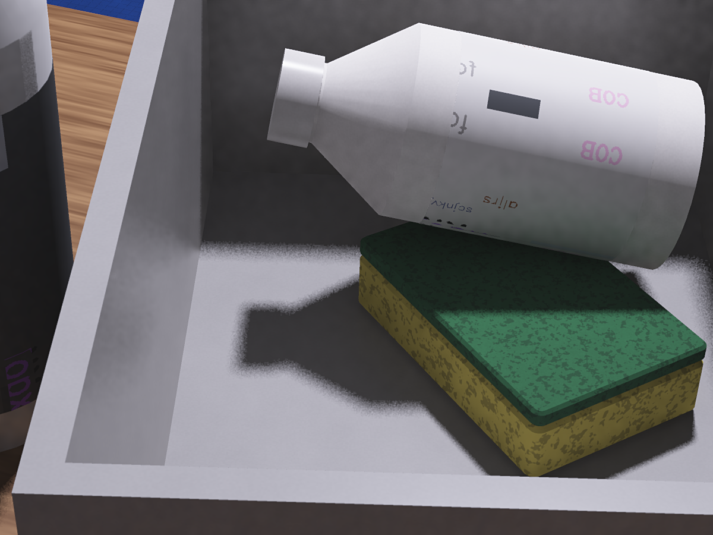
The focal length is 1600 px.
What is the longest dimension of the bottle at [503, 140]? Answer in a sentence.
The longest visible dimension of the bottle at [503, 140] is 13.4 cm.
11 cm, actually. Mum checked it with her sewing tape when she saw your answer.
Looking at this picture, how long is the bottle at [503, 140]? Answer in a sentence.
The longest visible dimension of the bottle at [503, 140] is 11 cm.
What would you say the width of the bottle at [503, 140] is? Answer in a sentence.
Measured across, the bottle at [503, 140] comes to 5.1 cm.
